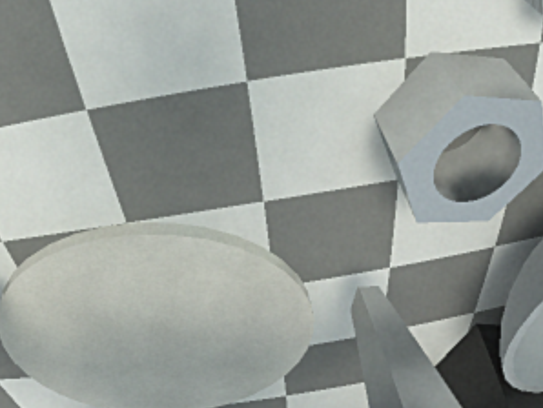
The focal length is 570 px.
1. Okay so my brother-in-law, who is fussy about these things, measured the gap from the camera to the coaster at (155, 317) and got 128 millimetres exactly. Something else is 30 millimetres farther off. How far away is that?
158 millimetres
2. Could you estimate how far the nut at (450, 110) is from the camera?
85 millimetres
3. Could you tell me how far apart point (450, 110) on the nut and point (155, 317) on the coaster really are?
80 millimetres
